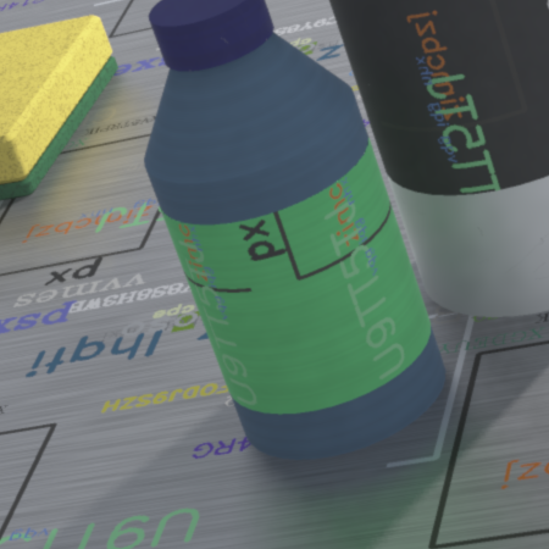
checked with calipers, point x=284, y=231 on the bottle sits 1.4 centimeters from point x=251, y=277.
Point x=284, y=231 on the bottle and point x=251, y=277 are 1.4 centimeters apart.
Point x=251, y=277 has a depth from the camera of 56.8 centimeters.
